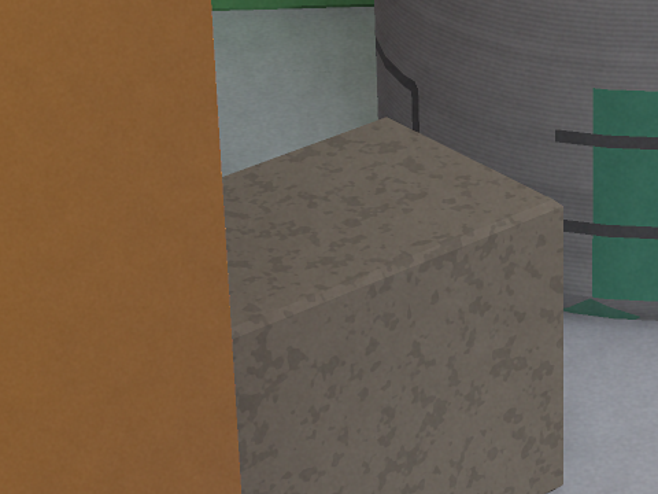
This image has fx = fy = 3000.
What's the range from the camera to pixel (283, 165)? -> Along the camera's viewing axis, pixel (283, 165) is 33.5 centimeters out.
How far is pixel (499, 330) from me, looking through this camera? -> The camera is separated from pixel (499, 330) by 32.5 centimeters.
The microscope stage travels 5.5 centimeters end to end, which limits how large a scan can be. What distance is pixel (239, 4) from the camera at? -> The range from the camera to pixel (239, 4) is 47 centimeters.
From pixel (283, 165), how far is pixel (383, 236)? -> As the crow flies, pixel (283, 165) to pixel (383, 236) is 2.1 centimeters.
